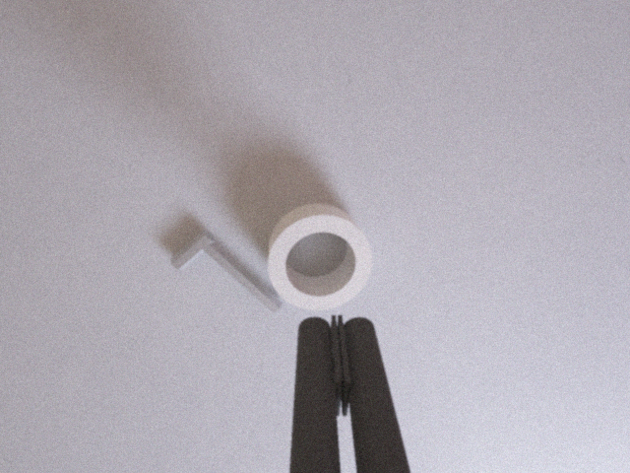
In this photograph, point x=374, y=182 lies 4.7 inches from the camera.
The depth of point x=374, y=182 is 4.7 inches.
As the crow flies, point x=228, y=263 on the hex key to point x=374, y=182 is 2.5 inches.
